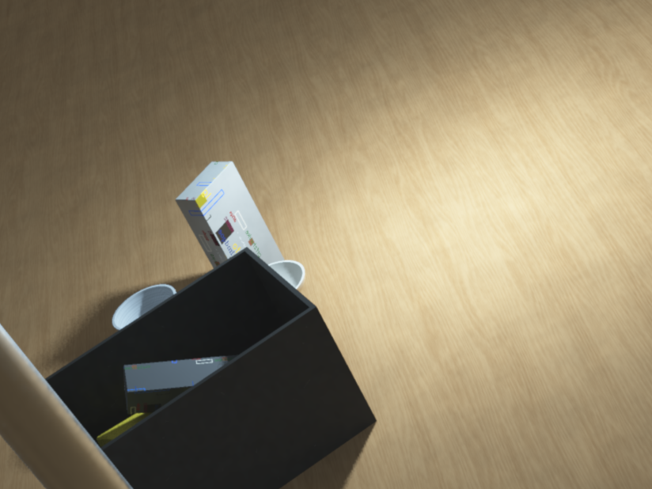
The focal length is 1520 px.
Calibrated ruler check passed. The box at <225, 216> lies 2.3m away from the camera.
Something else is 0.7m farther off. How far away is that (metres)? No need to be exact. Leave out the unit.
3
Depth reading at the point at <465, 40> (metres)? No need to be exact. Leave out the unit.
2.8
